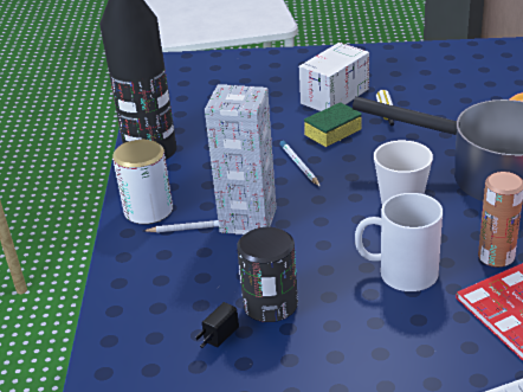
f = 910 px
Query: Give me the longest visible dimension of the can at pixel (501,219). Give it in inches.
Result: 5.5 inches
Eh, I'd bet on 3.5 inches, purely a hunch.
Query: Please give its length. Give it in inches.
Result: 5.5 inches
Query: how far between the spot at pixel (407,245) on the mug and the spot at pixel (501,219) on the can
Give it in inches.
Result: 5.5 inches
